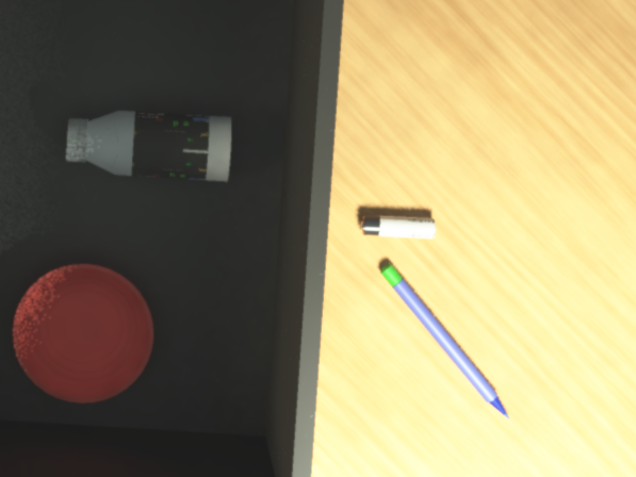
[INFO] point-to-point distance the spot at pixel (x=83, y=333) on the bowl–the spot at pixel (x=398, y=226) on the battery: 0.24 m
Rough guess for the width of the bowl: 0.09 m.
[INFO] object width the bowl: 0.1 m
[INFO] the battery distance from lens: 1.24 m
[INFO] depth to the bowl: 1.25 m
